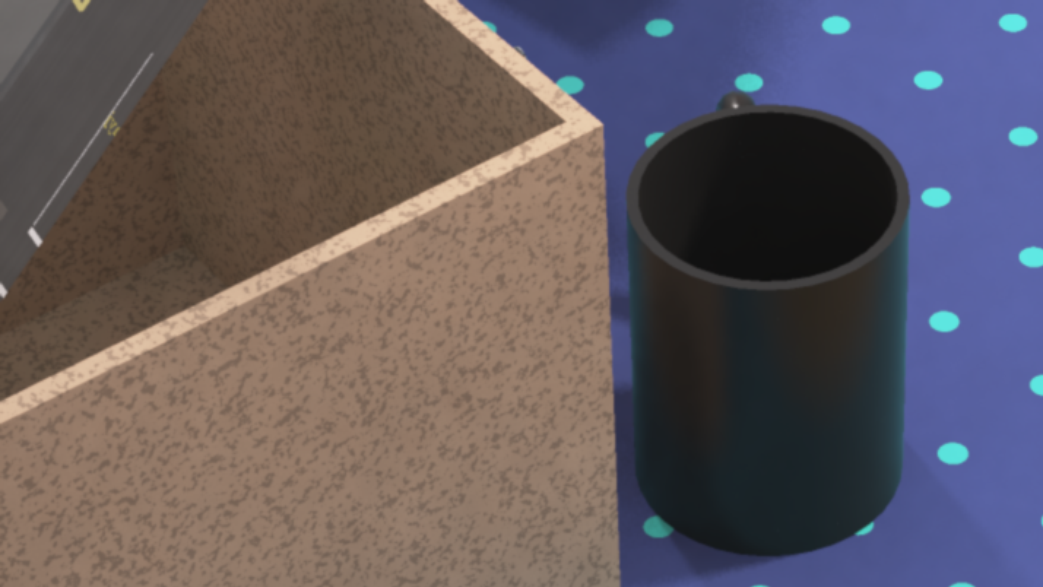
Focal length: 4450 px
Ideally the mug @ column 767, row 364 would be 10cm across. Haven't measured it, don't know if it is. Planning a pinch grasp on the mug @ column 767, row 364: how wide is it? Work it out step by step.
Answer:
Depth: about 111.6 cm
Endpoints: (630, 323), (906, 323)
Size in pixels = 906 - 630 = 276 px
Actual size = depth * size in pixels / focal length = 111.6 * 276 / 4450 = 6.9 cm
